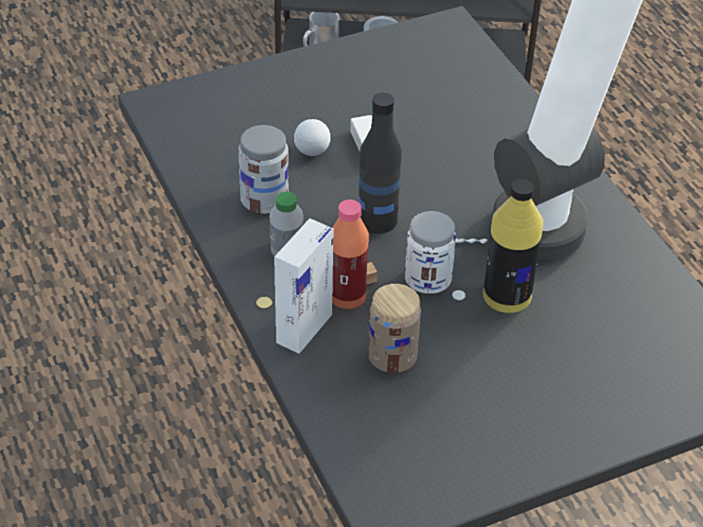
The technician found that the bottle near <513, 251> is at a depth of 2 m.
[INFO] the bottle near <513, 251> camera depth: 2 m
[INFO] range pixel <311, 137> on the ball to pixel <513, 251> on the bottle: 0.43 m
